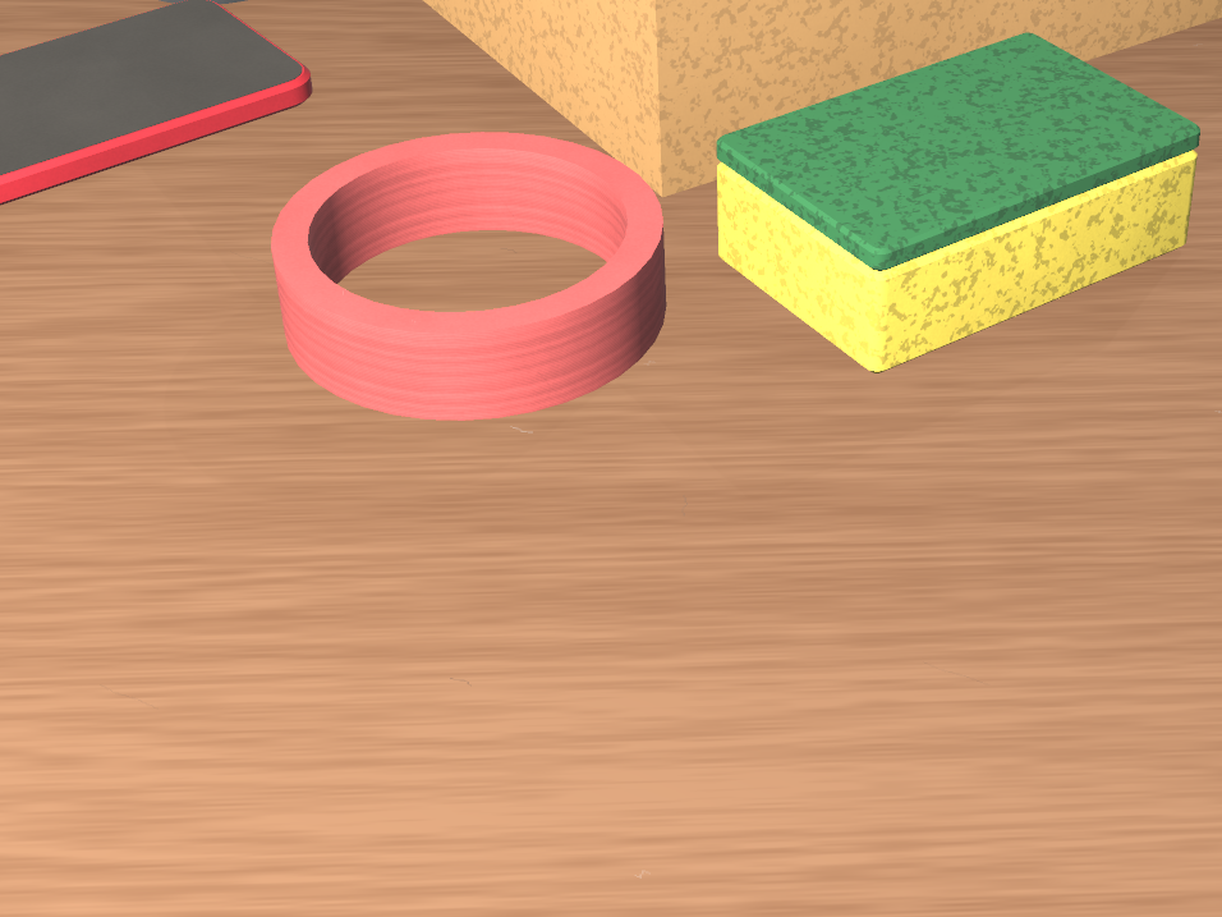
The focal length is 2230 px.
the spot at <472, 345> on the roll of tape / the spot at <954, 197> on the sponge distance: 4.7 inches
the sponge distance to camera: 20.7 inches
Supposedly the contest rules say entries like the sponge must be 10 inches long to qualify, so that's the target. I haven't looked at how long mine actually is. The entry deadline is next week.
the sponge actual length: 4.6 inches
